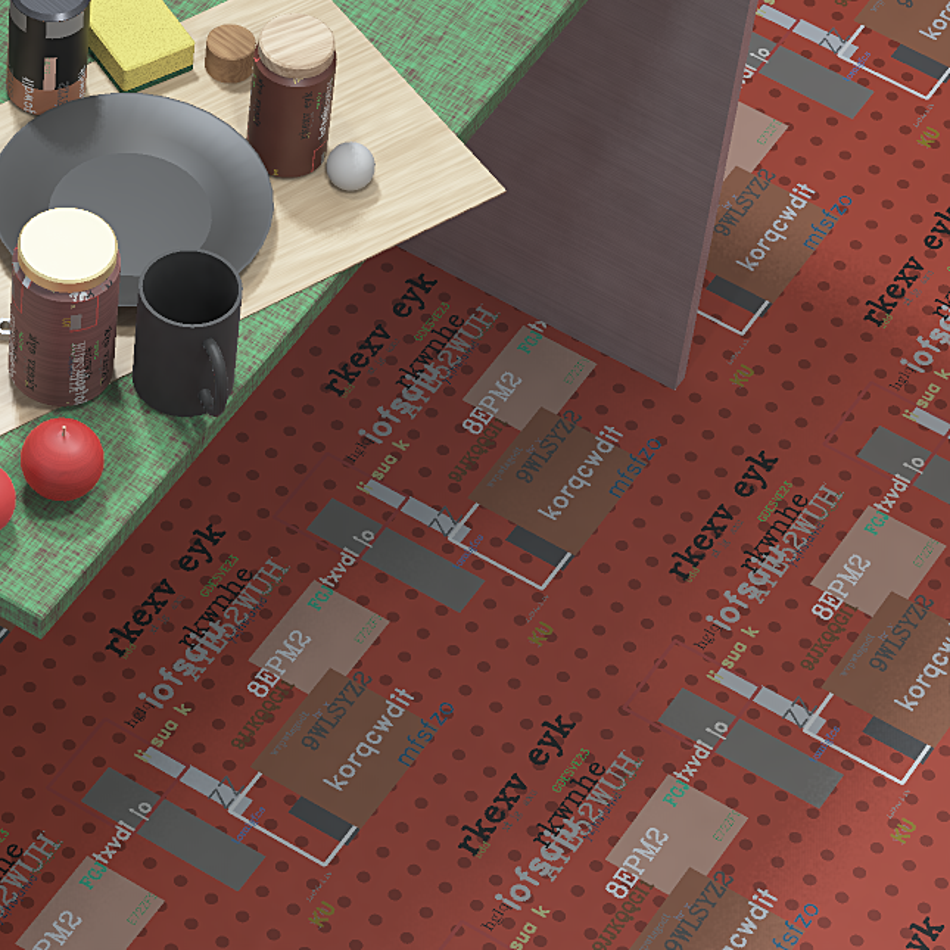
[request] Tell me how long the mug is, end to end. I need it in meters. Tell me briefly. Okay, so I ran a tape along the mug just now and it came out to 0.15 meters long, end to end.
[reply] The longest visible dimension of the mug is 0.15 meters.
